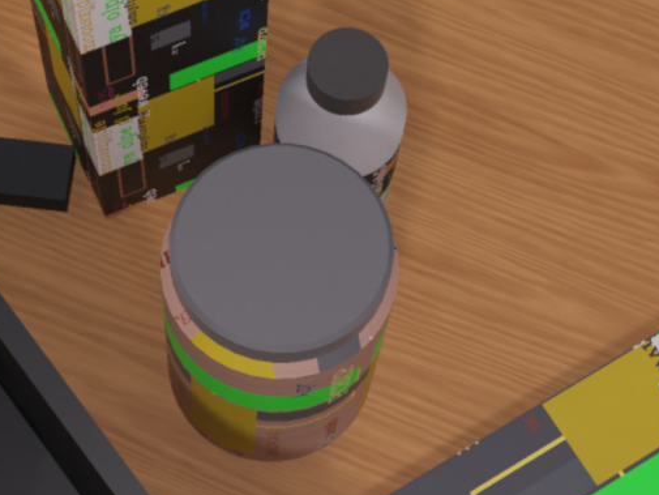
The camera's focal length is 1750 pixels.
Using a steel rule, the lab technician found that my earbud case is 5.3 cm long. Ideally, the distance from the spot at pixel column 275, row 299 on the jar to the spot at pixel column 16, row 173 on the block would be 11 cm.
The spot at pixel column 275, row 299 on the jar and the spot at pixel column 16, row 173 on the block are 19.1 cm apart.
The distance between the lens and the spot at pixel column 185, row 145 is 71 cm.
